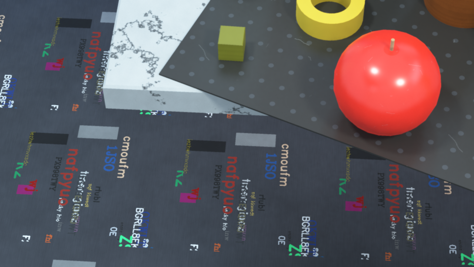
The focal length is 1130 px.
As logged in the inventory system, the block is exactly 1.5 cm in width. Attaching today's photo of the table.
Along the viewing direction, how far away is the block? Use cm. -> 62.7
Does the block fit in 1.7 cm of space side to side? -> Yes
